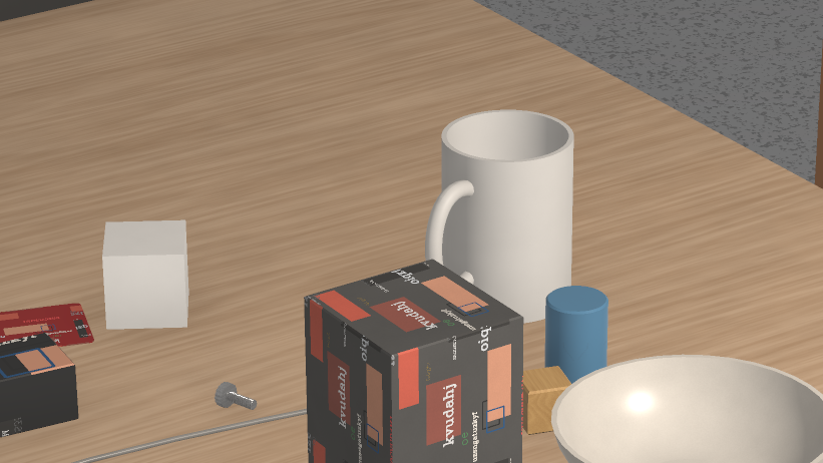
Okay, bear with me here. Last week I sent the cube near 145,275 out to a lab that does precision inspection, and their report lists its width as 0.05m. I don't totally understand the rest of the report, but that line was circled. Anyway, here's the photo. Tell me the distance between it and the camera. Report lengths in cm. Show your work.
Real span: about 5.0 cm (your figure)
Opposite edges: (104, 275), (188, 273)
Apparent span = sqrt((188 - 104)^2 + (275 - 273)^2) = 84 px
Focal length: about 3220 px
Distance from the camera = focal length * real span / apparent span = 3220 * 5.0 / 84 = 191.7 cm
